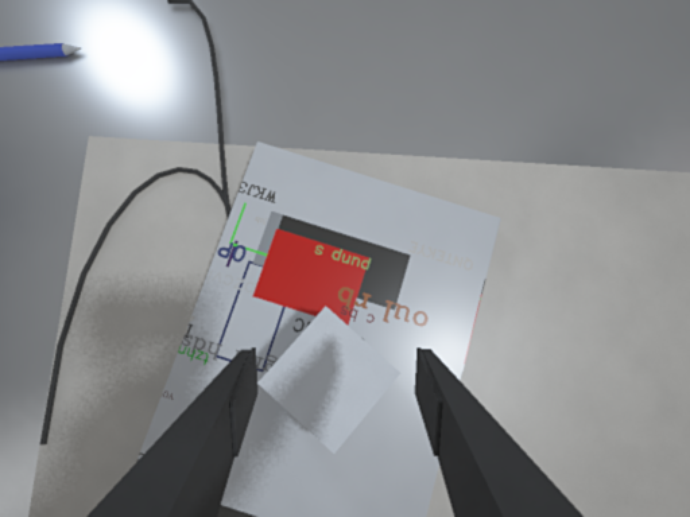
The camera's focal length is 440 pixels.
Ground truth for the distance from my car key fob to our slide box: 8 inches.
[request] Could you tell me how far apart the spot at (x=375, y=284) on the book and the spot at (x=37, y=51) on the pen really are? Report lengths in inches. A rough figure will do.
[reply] 11
